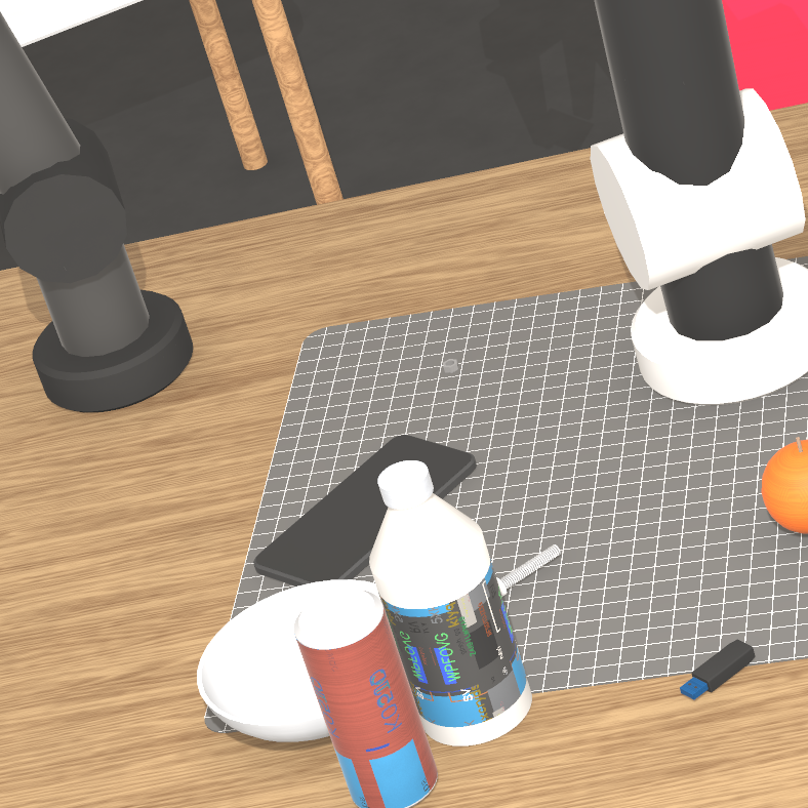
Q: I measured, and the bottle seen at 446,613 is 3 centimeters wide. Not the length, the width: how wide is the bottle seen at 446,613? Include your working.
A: True size = 3.0 cm, as given
No estimate is needed, so the answer is 3.0 cm.
